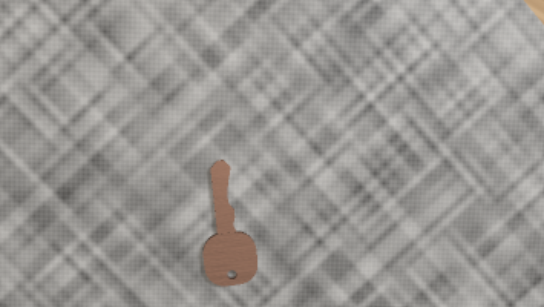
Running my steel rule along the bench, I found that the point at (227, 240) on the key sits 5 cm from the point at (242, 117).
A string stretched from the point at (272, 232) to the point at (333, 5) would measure 9 cm.
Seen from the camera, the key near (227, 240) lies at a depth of 23 cm.
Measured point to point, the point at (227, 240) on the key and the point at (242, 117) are 5 cm apart.
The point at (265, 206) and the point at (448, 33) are 10 cm apart.
